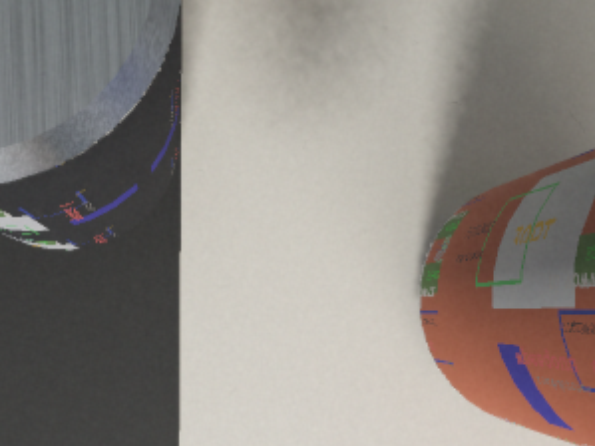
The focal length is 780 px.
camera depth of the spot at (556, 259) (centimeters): 15.4
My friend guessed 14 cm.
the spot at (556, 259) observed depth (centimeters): 15.4
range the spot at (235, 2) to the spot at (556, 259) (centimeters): 13.5
